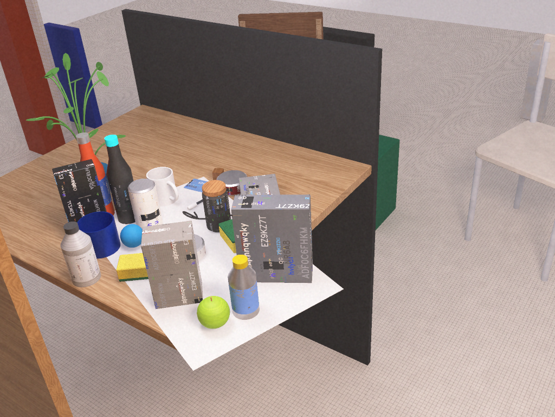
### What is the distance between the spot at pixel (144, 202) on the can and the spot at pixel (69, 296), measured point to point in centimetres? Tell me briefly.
Looks like 132 centimetres.

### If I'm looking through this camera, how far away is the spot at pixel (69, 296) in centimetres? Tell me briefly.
About 256 centimetres from the camera.

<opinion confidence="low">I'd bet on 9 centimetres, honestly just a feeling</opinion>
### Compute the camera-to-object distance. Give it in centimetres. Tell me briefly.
Maybe 256 centimetres.

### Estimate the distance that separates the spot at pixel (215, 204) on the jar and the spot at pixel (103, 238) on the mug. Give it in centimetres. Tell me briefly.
Roughly 27 centimetres.

